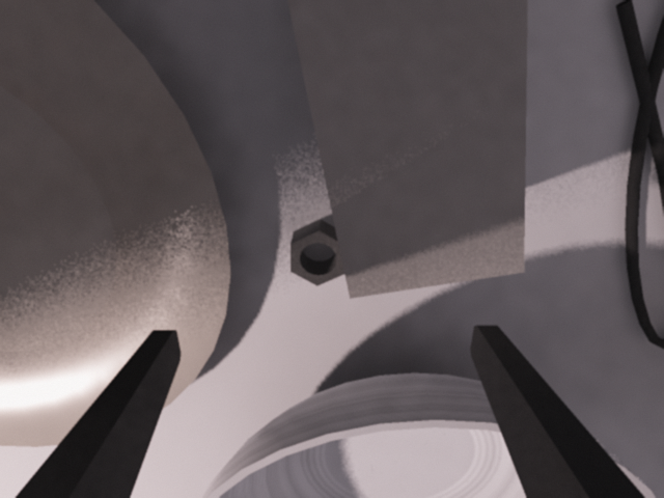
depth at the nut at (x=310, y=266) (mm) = 160
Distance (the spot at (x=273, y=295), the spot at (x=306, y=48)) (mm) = 104
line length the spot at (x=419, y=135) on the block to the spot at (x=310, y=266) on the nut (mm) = 75
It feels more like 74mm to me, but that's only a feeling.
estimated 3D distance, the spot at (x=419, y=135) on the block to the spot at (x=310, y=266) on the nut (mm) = 75
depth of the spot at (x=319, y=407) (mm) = 141
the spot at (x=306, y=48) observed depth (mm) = 89
